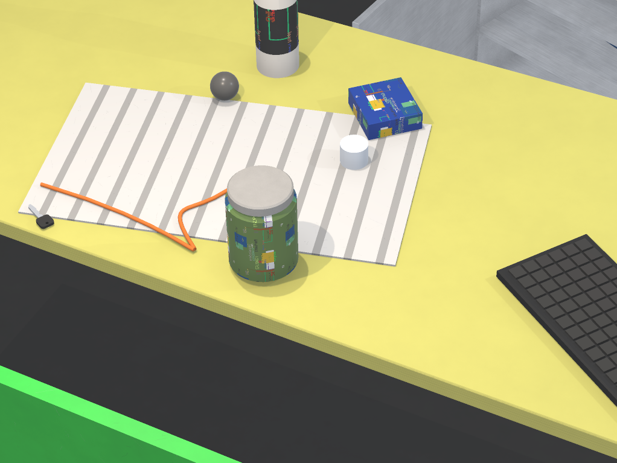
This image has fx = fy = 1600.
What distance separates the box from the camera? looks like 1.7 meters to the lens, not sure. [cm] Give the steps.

Physical size ≈ 8.2 cm
Endpoints: (355, 114), (415, 101)
Apparent size = √((415 - 355)² + (114 - 101)²) = 61 px
Depth = focal length × physical size / apparent size = 1600 × 8.2 / 61 = 215.1 cm
